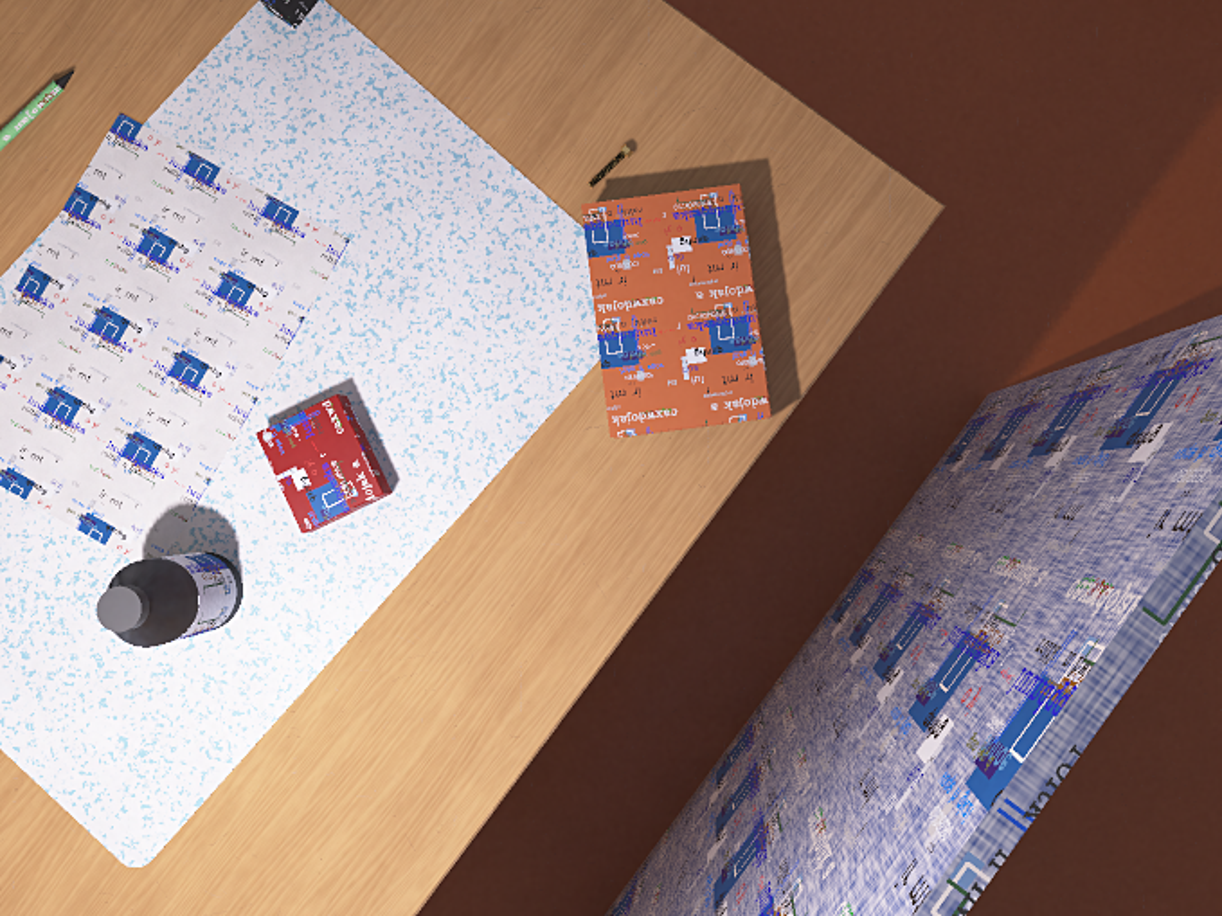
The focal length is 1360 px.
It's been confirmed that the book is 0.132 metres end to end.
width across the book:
0.09 metres.
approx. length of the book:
0.132 metres.
